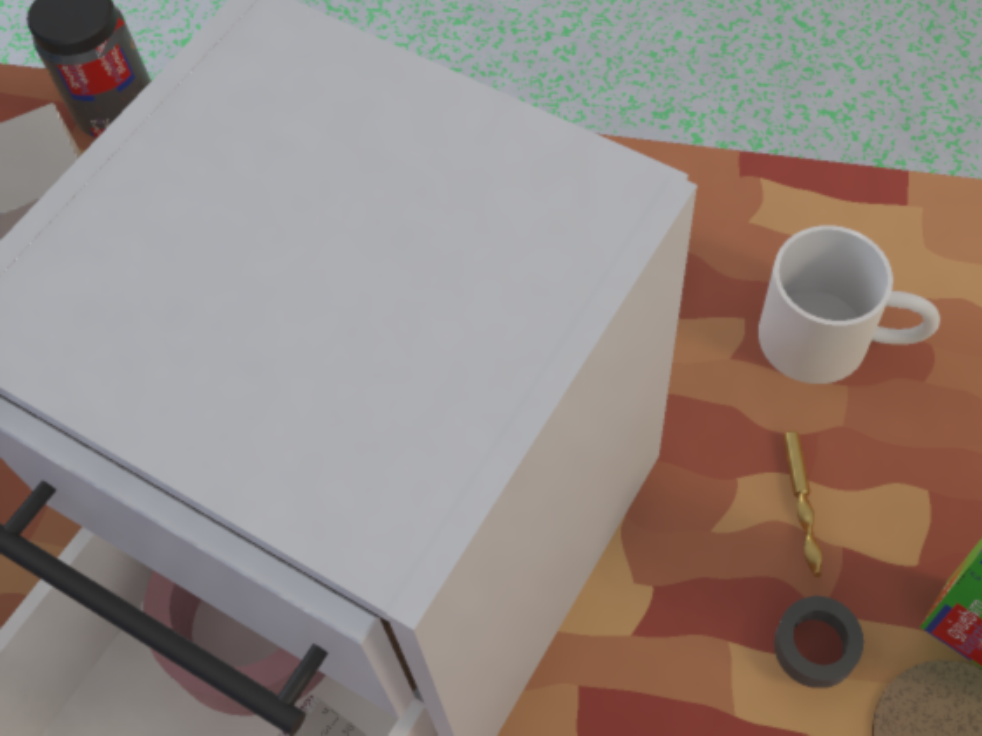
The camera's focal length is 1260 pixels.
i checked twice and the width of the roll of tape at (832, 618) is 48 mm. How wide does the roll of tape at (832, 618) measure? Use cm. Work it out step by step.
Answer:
Real span ≈ 4.8 cm (as stated)
So the width is 4.8 cm.
